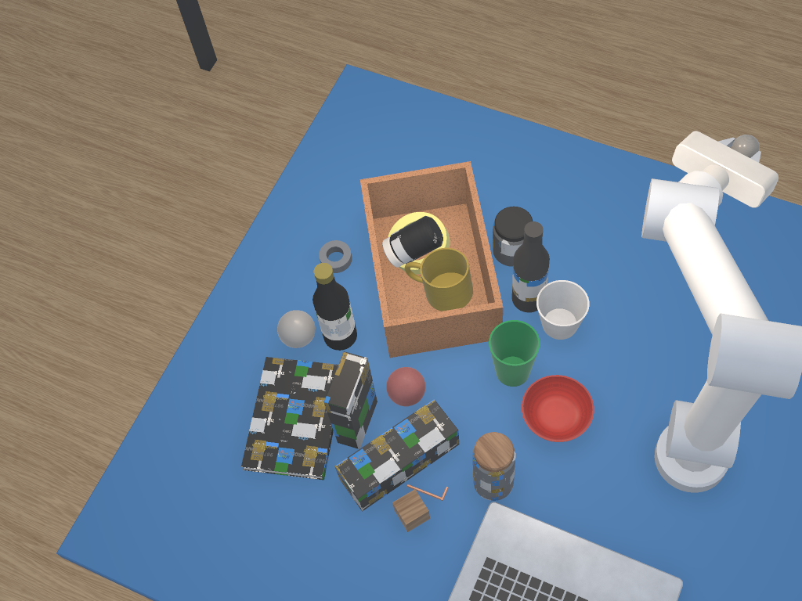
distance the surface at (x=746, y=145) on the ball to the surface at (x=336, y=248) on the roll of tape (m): 0.74
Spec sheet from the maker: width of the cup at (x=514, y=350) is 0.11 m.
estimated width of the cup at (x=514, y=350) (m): 0.11
